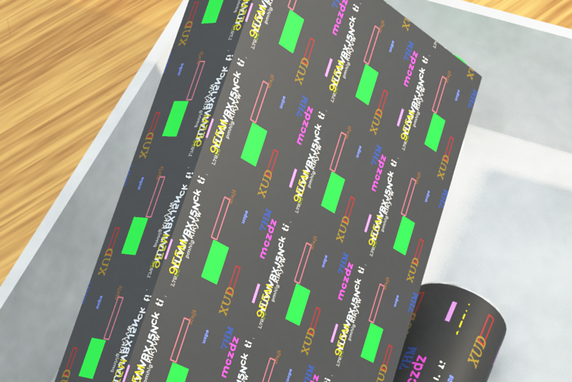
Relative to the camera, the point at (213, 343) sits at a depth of 74.6 cm.
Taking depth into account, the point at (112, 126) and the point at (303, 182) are 20.1 cm apart.
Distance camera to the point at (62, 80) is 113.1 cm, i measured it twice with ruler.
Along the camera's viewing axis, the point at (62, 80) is 113.1 cm out.
